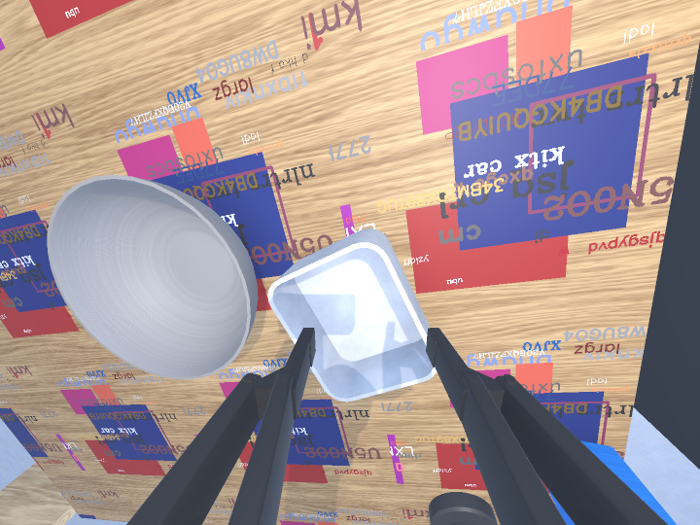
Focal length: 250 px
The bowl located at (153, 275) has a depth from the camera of 28.9 centimetres.
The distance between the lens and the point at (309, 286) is 27.3 centimetres.
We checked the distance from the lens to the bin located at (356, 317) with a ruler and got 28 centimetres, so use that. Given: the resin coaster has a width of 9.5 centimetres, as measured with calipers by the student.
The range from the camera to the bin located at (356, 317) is 28 centimetres.
